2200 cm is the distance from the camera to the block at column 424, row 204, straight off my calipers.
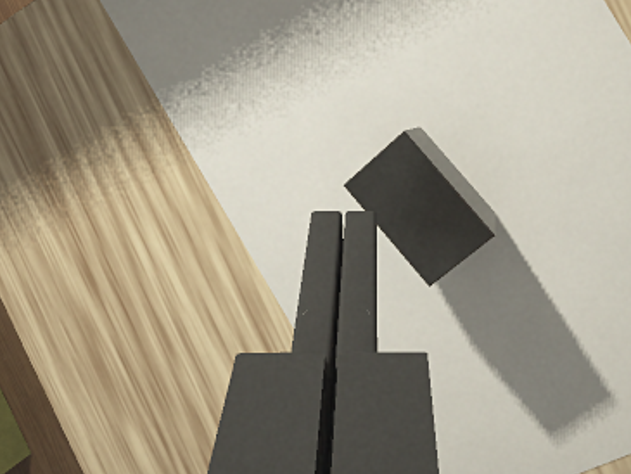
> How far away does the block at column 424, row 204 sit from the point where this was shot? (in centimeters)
It looks closer to 25.7 cm, so I'd double-check that 2200 cm.
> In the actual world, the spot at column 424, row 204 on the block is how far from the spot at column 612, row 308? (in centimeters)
13.8 cm.
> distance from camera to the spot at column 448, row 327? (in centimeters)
33.1 cm.
